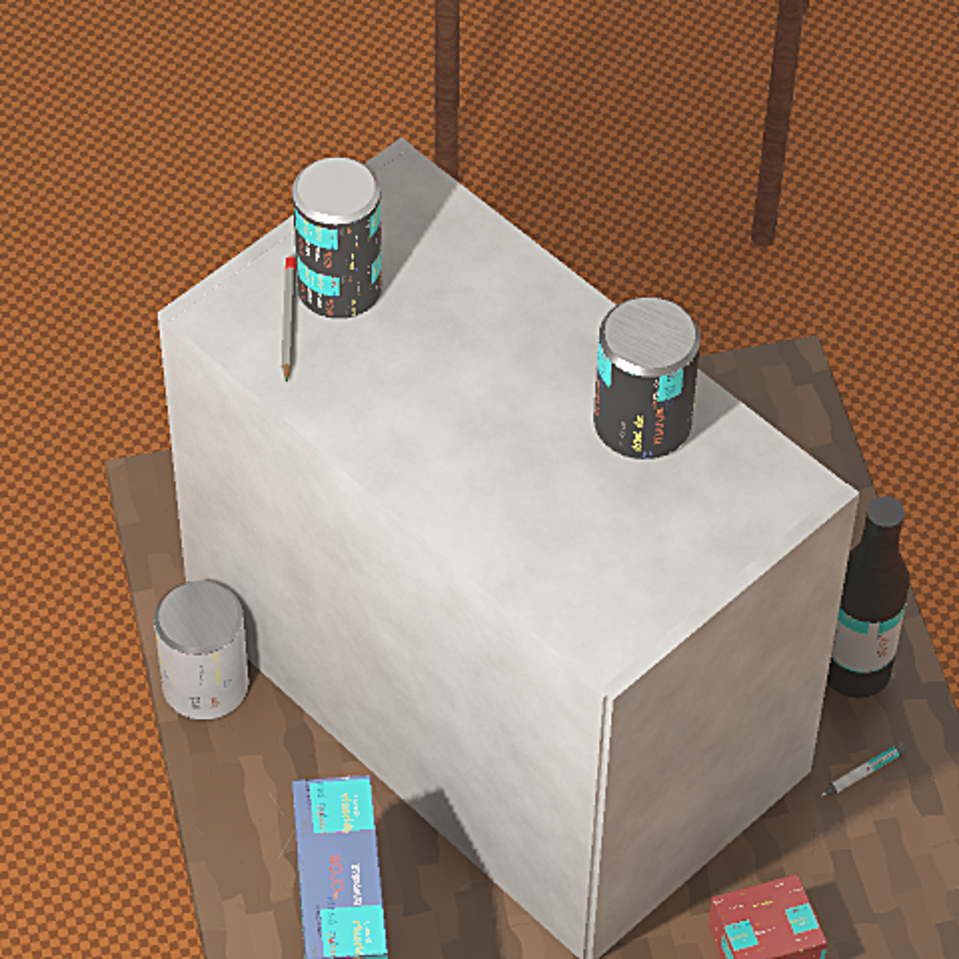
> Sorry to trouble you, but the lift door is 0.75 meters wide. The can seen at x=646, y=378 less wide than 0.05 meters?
no
